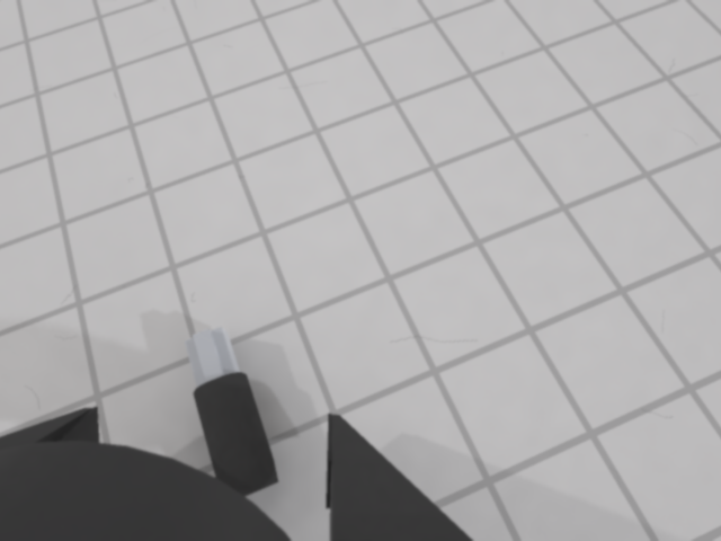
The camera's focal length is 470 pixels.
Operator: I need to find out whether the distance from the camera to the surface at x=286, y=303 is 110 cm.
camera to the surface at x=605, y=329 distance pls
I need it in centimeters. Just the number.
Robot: 14.8
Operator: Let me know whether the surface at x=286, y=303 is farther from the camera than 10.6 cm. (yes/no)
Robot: yes
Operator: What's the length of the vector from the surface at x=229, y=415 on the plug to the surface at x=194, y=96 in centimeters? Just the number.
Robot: 12.8
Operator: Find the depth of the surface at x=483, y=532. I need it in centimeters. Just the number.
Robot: 12.7
